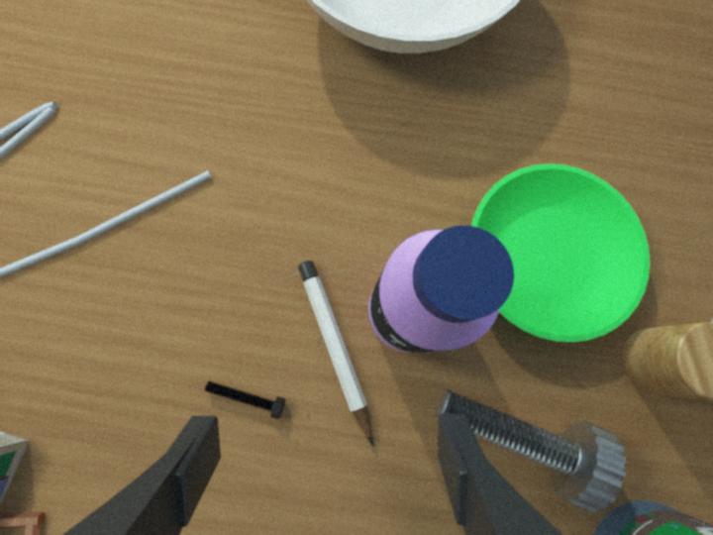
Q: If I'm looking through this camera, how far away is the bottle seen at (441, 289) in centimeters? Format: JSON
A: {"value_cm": 13.6}
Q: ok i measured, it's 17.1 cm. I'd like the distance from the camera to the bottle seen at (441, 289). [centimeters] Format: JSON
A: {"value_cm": 17.1}
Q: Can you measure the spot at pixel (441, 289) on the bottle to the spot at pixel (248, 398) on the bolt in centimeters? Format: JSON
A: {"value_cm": 16.5}
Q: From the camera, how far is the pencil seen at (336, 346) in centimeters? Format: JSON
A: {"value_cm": 28.6}
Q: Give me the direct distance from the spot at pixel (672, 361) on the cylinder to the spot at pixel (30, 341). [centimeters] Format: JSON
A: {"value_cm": 39.8}
